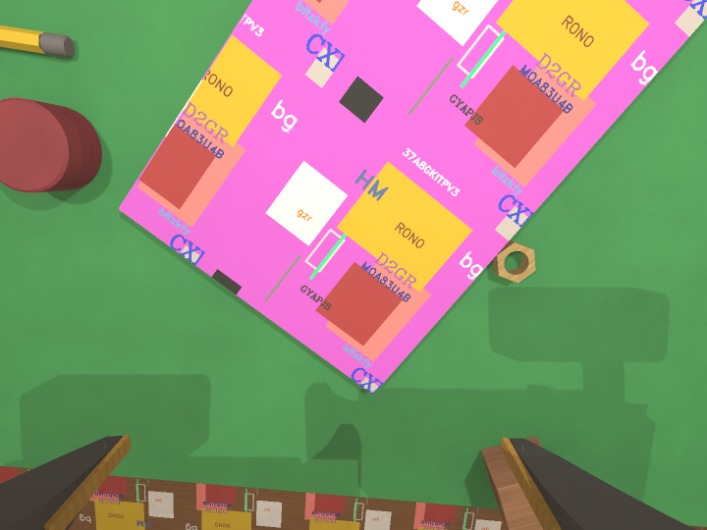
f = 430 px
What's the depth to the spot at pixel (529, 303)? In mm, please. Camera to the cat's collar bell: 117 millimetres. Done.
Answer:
approximately 242 millimetres
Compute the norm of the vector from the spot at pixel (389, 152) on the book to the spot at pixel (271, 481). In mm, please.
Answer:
approximately 214 millimetres
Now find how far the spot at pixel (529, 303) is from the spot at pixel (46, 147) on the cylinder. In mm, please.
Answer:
approximately 258 millimetres
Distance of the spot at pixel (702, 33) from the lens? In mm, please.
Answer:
approximately 209 millimetres
